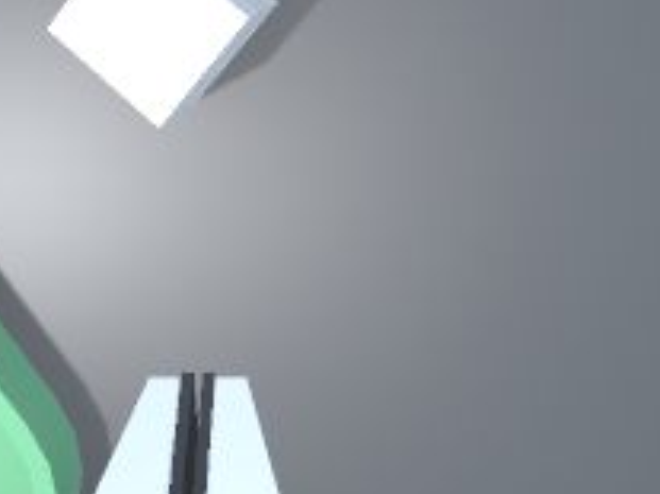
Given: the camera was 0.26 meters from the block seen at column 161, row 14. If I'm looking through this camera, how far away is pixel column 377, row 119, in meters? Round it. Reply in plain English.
Pixel column 377, row 119 is at a depth of 0.3 meters.
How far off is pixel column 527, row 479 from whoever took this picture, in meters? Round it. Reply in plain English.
The depth of pixel column 527, row 479 is 0.32 meters.
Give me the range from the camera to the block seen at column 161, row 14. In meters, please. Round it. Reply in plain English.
The depth of the block seen at column 161, row 14 is 0.26 meters.
